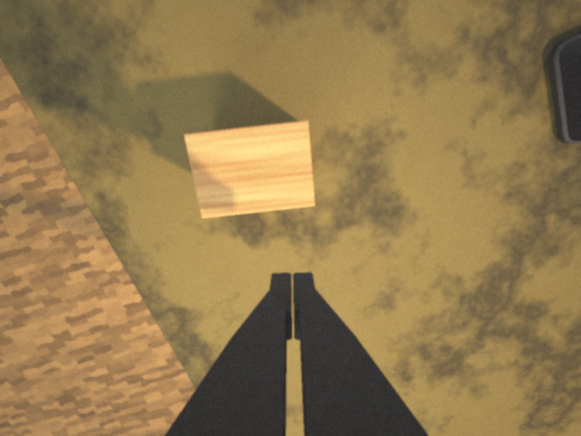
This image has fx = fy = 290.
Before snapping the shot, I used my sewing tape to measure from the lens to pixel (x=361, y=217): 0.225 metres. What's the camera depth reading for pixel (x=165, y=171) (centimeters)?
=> 20.9
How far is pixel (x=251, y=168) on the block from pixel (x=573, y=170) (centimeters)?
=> 24.8
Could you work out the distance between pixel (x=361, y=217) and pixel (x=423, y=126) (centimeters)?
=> 7.9
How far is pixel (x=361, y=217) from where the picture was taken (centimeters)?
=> 22.5
